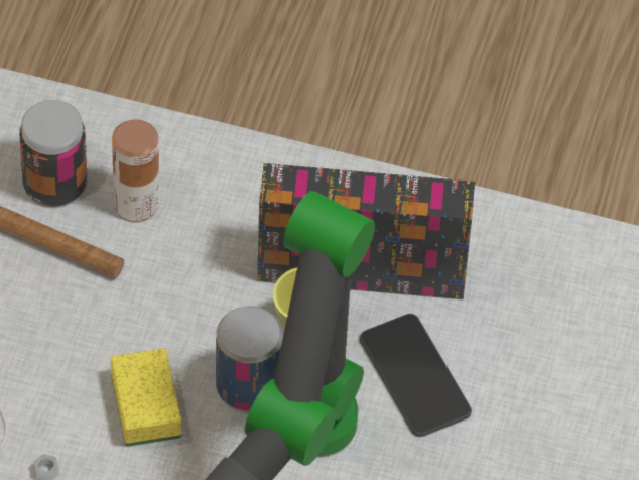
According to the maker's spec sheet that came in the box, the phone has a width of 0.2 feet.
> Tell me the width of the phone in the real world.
0.2 feet.
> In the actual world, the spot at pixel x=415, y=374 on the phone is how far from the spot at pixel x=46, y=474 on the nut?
Around 1.2 feet.
